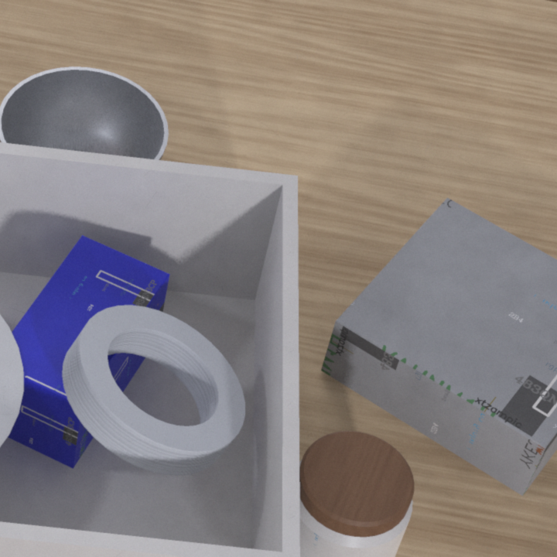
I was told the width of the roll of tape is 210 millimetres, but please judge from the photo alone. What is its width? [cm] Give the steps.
Depth ≈ 108.7 cm
Edges: (77, 338), (230, 443)
Apparent span = √((230 - 77)² + (443 - 338)²) = 186 px
Focal length ≈ 1820 px
Physical span = depth · apparent span / focal length = 108.7 · 186 / 1820 = 11.1 cm
